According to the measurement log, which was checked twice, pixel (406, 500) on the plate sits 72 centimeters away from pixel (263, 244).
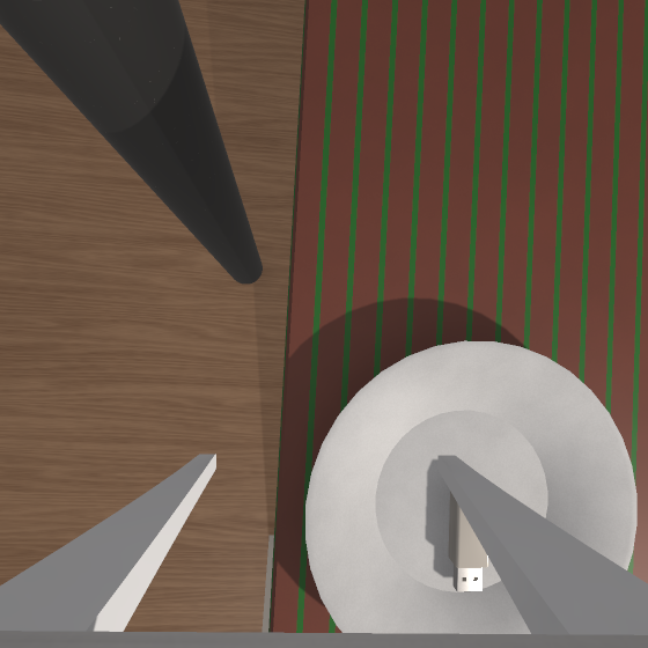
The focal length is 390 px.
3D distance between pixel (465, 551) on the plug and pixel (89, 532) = 11.6 centimeters
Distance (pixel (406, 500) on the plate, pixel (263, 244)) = 72 centimeters
